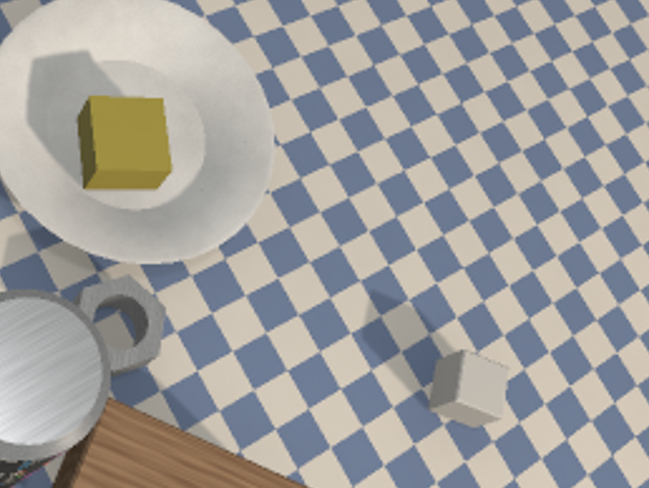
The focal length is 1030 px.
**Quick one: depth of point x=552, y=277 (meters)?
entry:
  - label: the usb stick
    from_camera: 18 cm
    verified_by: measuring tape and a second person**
0.588

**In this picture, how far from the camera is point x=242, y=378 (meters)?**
0.485

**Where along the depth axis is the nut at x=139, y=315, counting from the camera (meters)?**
0.46

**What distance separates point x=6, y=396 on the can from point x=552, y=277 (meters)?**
0.361

